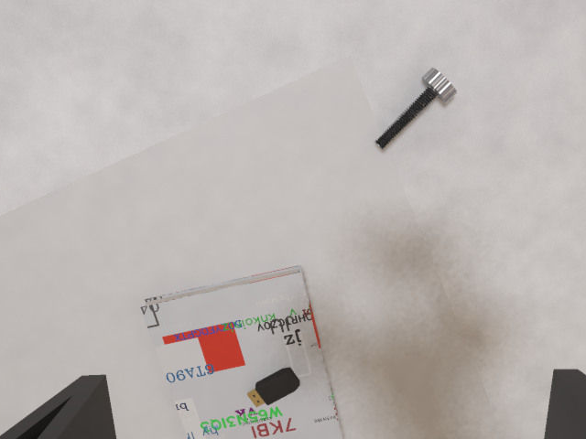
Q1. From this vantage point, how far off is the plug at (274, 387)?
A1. 42 centimeters

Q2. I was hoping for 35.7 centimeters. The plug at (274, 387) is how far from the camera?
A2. 42 centimeters

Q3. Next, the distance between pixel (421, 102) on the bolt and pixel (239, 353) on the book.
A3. 23.3 centimeters

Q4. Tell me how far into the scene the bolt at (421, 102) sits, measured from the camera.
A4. 35.8 centimeters

